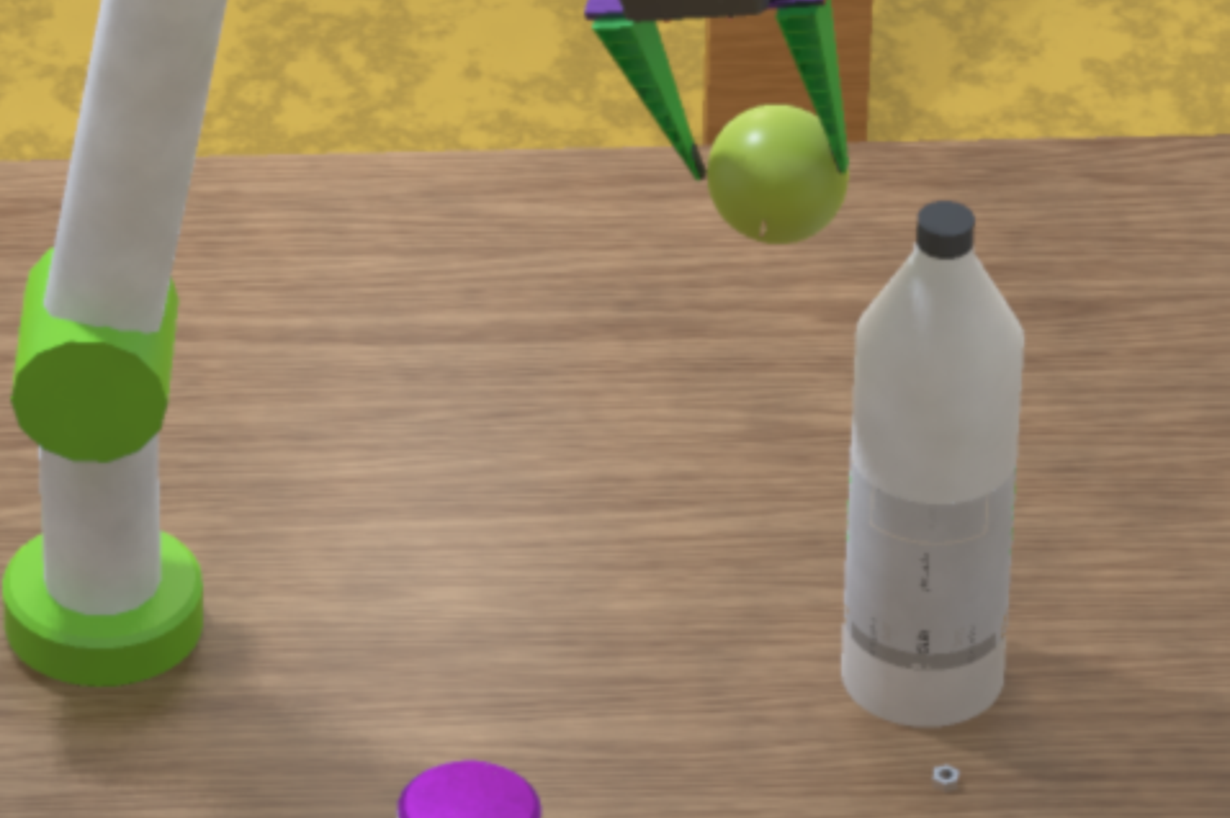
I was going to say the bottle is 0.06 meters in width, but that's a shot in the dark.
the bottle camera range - 4.05 meters
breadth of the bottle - 0.09 meters
